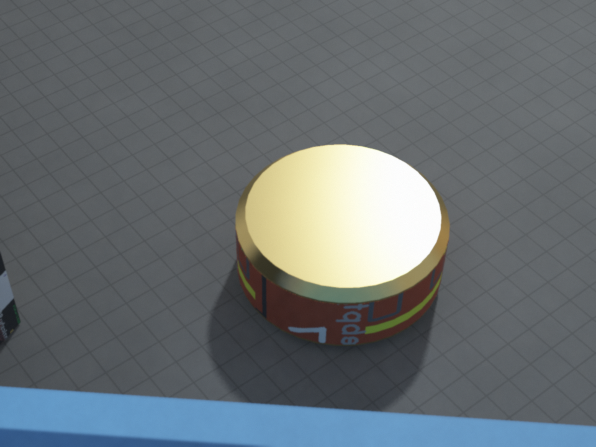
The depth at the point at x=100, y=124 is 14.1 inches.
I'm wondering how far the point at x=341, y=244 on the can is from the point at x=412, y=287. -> 0.9 inches
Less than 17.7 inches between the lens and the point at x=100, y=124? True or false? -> true
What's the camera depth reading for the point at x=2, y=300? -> 11.3 inches
